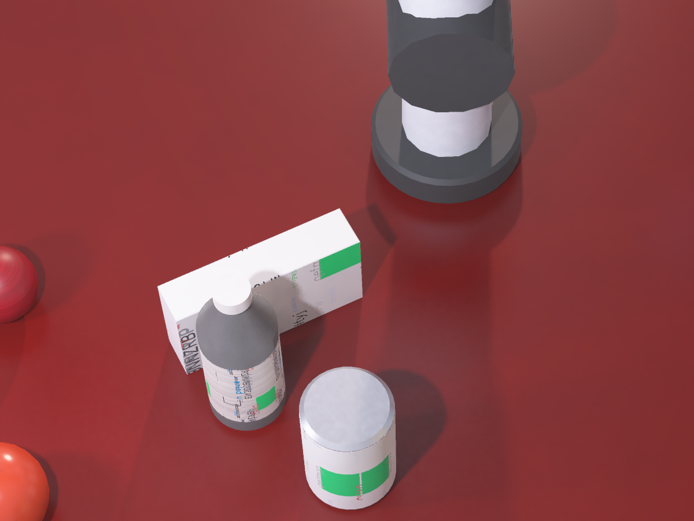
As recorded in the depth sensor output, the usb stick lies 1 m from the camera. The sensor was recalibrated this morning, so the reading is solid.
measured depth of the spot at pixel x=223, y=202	1.7 m
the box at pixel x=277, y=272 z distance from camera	1.5 m
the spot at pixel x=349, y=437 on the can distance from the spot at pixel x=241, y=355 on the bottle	0.1 m
